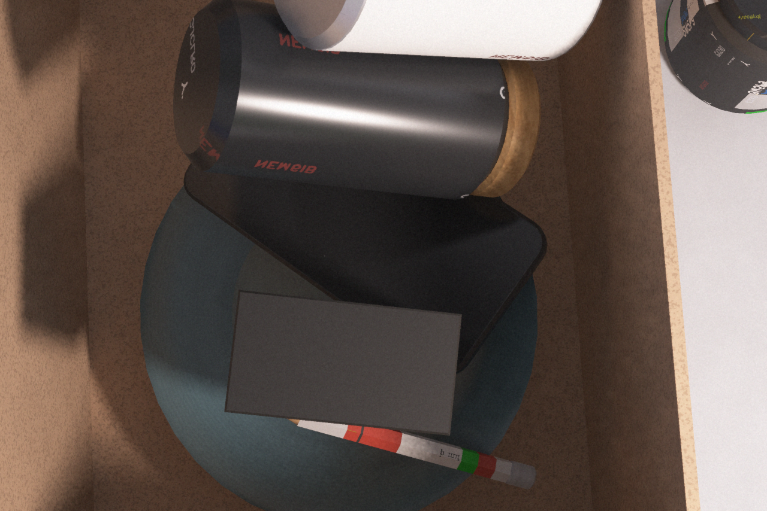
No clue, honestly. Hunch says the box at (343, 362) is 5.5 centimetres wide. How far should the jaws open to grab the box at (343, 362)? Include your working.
Distance from the camera ≈ 48.5 cm
Edges: (337, 423), (349, 302)
Apparent span = √((349 − 337)² + (423 − 302)²) = 122 px
Focal length ≈ 1330 px
Actual span = distance from the camera × apparent span / focal length = 48.5 × 122 / 1330 = 4.4 cm
